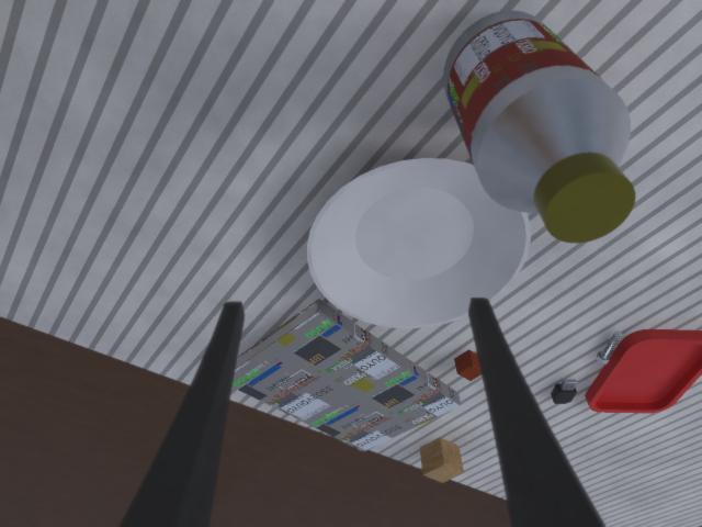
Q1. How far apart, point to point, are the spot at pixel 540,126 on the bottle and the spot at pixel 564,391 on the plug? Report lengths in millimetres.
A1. ~357 mm

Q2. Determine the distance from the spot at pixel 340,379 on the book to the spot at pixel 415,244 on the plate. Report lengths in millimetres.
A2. ~158 mm

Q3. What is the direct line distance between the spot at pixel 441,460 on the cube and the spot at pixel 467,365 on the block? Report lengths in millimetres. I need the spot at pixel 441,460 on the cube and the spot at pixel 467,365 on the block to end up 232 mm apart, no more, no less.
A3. ~154 mm

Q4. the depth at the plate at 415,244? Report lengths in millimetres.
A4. ~339 mm

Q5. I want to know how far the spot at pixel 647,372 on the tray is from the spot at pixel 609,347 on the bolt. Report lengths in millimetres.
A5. ~68 mm

